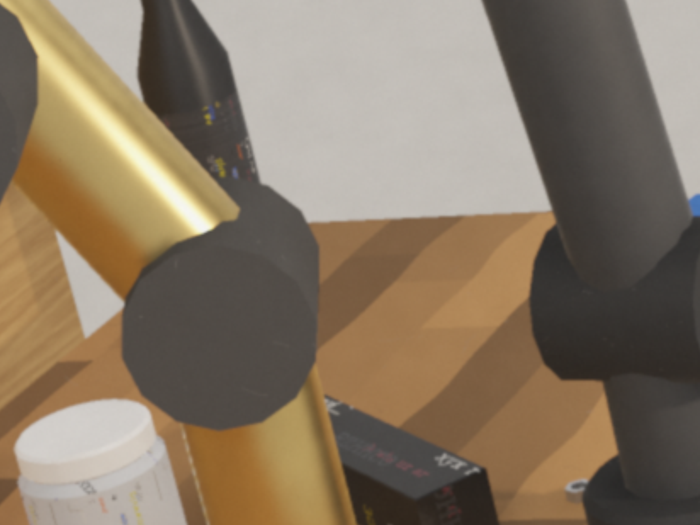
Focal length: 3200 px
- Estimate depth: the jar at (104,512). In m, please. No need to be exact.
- It's about 1.6 meters away.
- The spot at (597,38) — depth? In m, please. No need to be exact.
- Somewhere near 1.4 meters.
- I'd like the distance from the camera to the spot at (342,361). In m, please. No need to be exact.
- 1.9 meters from the camera.
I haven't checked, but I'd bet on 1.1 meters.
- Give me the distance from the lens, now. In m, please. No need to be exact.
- Maybe 1.9 meters.
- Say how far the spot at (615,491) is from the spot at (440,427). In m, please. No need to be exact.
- Close to 0.2 meters.
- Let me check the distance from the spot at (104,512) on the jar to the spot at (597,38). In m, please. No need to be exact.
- ~0.4 meters
